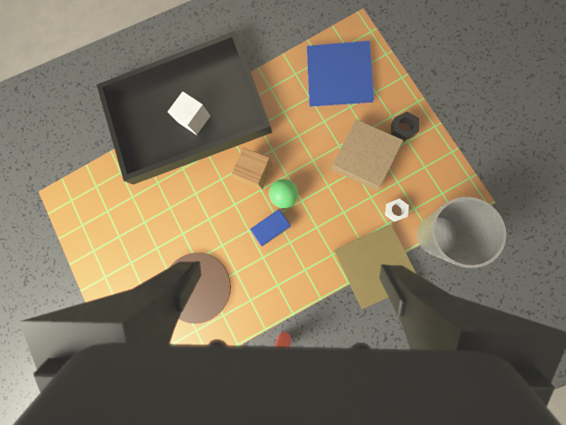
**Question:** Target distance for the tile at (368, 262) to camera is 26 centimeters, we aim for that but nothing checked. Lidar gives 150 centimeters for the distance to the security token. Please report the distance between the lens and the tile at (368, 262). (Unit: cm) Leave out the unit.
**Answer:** 39

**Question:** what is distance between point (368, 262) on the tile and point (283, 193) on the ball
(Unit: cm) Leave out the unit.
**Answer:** 14

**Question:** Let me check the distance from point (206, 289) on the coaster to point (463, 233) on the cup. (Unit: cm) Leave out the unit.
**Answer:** 34

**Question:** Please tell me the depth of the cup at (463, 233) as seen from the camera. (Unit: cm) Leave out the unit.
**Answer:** 38

